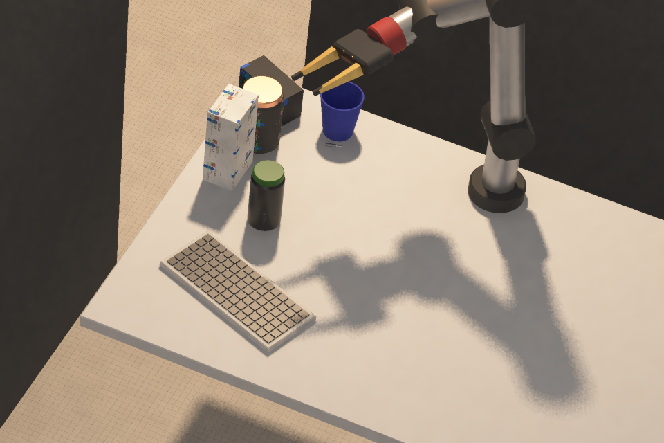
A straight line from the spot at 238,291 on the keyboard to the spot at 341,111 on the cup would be 1.6ft long.
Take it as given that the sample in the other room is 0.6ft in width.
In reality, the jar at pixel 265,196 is 0.2ft wide.
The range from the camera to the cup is 18.7ft.
